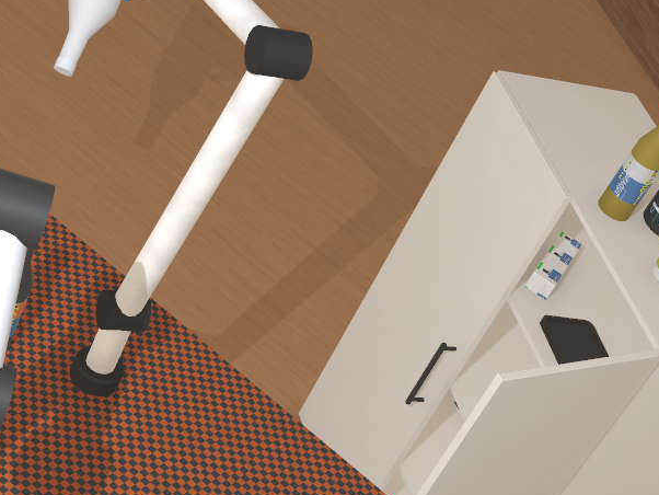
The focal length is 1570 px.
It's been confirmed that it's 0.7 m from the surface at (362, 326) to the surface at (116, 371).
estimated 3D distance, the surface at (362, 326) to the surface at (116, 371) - 0.7 m
